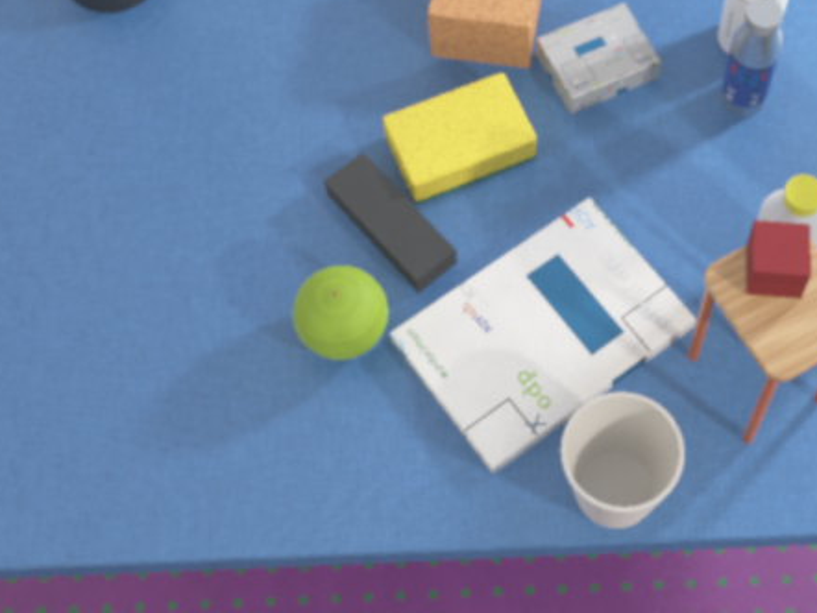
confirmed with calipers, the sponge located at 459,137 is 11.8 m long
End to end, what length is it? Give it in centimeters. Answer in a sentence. I think there's been a mix-up: it looks like 11.8 centimetres, not 11.8 m.
